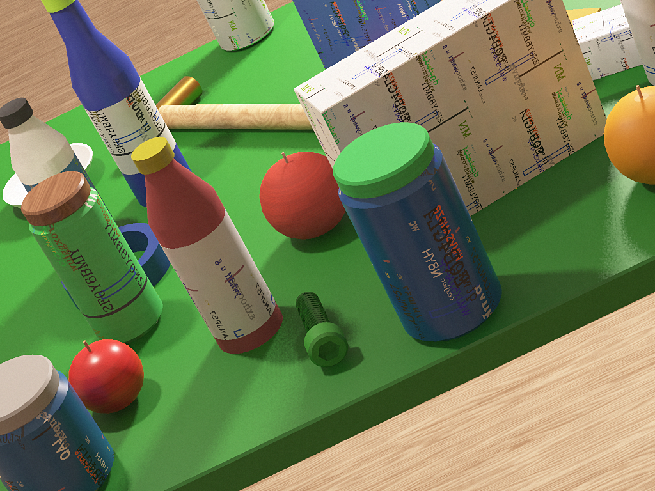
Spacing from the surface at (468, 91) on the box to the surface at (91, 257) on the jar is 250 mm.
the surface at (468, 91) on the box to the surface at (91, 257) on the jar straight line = 250 mm
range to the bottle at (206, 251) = 915 mm
